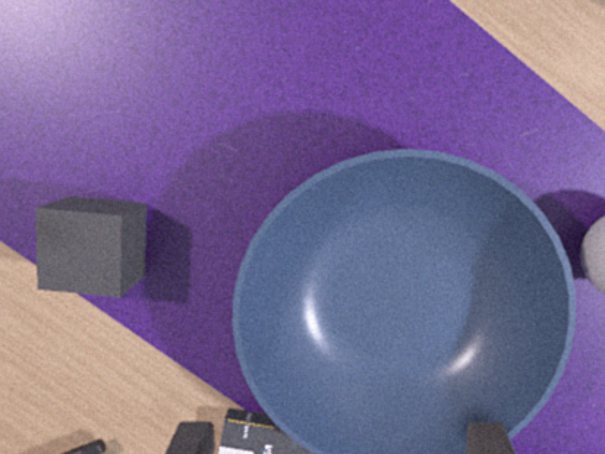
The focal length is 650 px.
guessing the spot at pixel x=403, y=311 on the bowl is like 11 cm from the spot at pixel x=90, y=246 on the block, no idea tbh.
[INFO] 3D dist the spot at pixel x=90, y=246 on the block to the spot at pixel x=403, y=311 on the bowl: 15 cm
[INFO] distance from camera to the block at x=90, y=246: 29 cm
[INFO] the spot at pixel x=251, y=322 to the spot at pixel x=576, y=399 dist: 18 cm
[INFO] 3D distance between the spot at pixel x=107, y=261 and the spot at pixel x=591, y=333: 24 cm
